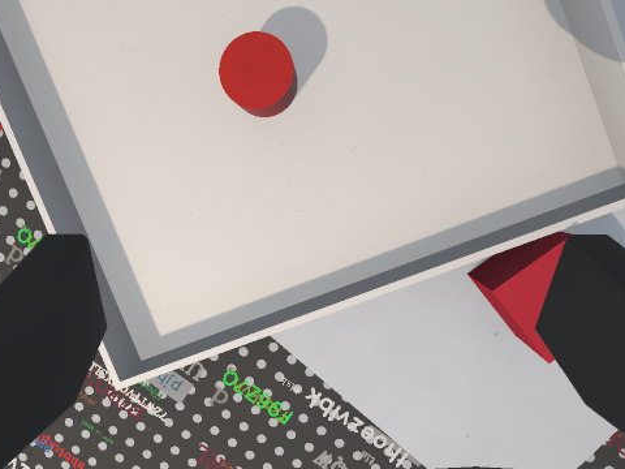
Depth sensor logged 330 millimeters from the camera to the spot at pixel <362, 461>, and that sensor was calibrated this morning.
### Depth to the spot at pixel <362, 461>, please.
330 millimeters

